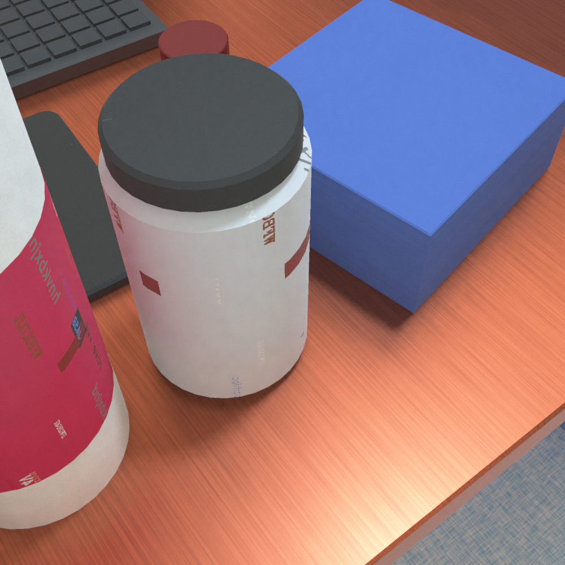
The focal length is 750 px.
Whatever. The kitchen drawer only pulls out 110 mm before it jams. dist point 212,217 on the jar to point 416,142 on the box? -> approximately 160 mm
